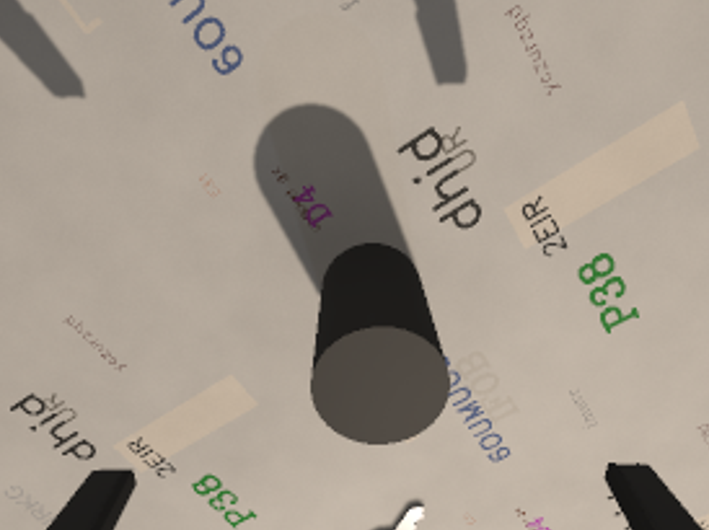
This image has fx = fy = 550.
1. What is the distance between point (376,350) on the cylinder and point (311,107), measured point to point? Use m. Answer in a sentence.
Measured point to point, point (376,350) on the cylinder and point (311,107) are 0.081 m apart.
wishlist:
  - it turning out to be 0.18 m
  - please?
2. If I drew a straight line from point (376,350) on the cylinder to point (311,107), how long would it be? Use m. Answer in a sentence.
The straight-line distance between point (376,350) on the cylinder and point (311,107) is 0.081 m.
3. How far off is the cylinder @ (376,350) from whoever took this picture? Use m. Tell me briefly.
The cylinder @ (376,350) is at a depth of 0.131 m.
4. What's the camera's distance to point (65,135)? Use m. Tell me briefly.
The scene depth at point (65,135) is 0.176 m.
